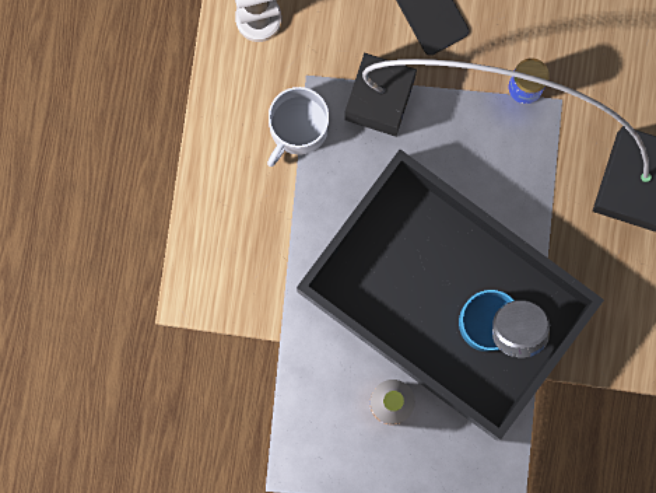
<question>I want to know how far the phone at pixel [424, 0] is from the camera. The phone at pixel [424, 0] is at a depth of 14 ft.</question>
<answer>14 ft</answer>
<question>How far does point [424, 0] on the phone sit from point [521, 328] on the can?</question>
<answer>2 ft</answer>
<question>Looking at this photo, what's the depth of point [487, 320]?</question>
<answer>14 ft</answer>
